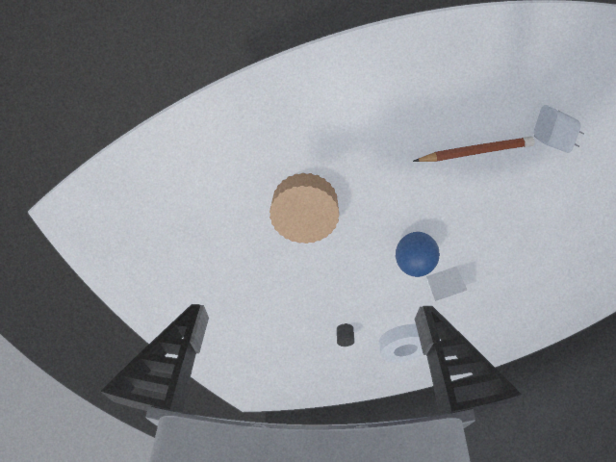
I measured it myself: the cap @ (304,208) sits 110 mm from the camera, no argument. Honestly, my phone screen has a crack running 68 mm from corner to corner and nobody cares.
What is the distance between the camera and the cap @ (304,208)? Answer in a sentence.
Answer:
No need to estimate: it's 110 mm.
